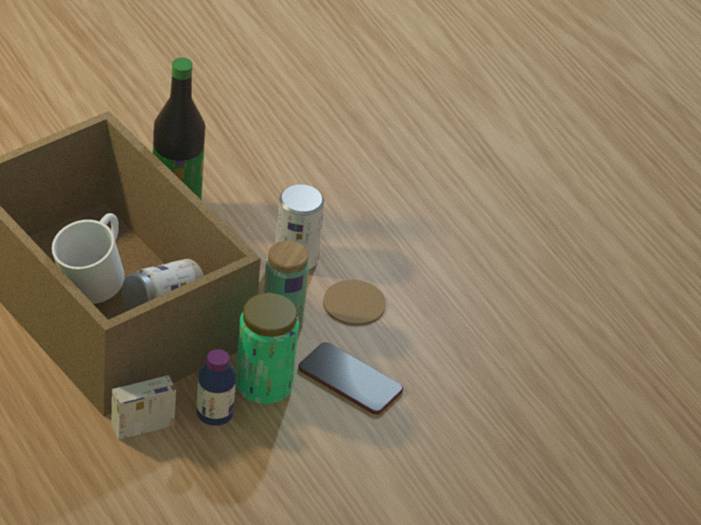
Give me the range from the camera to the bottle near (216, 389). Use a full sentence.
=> Seen from the camera, the bottle near (216, 389) lies at a depth of 3.32 metres.
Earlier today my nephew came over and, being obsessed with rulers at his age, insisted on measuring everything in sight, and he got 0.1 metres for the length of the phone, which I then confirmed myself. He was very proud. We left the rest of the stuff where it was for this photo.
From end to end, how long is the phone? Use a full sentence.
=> Along its longest axis, the phone measures 0.1 metres.
